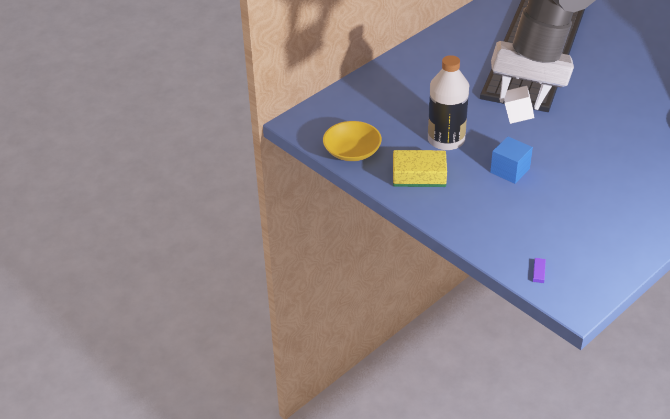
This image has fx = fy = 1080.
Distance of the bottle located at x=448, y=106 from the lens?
185 centimetres
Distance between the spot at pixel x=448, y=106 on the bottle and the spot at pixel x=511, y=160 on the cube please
14 centimetres
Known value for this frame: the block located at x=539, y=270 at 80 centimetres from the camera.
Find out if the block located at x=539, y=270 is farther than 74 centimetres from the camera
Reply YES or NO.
YES
